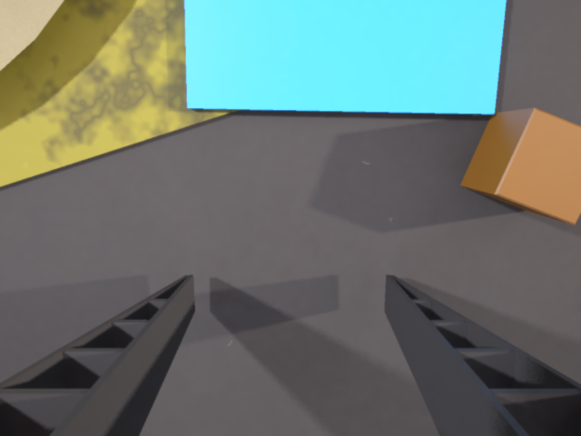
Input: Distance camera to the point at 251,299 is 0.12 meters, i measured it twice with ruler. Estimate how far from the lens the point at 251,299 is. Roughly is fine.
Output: No need to estimate: it's 0.12 meters.
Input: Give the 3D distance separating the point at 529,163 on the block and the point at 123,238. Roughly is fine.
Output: I get 0.1 meters.
